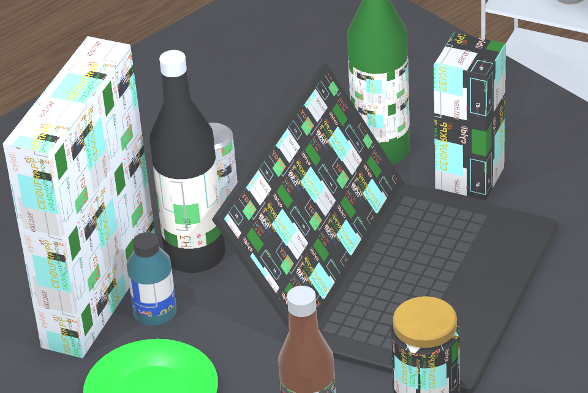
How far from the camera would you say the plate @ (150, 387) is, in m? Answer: 2.38 metres
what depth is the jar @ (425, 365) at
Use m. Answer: 2.23 metres
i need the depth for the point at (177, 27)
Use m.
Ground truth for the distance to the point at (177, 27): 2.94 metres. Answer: 2.94 metres
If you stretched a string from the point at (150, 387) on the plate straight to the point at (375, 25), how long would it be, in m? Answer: 0.53 metres
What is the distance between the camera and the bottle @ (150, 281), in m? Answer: 2.42 metres
